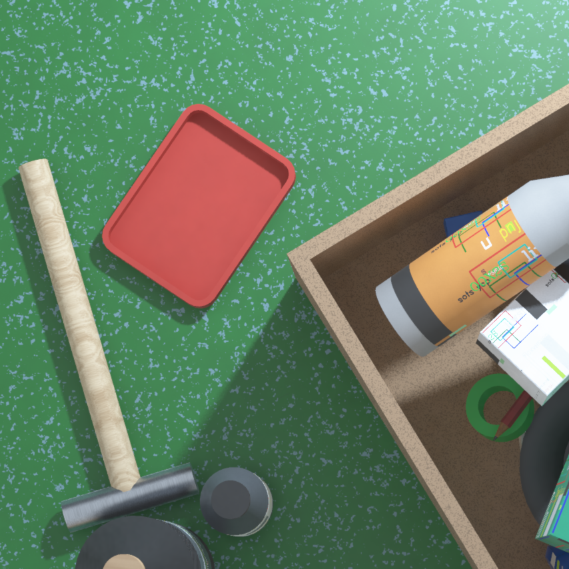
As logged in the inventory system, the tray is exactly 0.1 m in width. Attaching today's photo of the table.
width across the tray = 0.1 m
